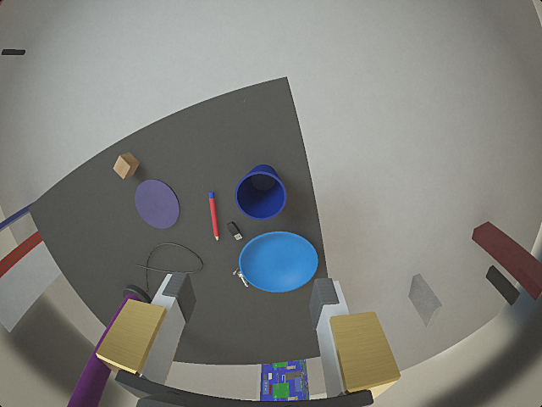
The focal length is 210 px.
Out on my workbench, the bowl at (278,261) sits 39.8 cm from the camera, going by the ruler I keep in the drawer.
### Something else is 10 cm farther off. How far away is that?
It works out to 49.8 cm.

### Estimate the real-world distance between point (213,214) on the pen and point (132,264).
28 cm

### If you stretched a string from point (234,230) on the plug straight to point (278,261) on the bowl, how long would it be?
It comes to 10.8 cm.

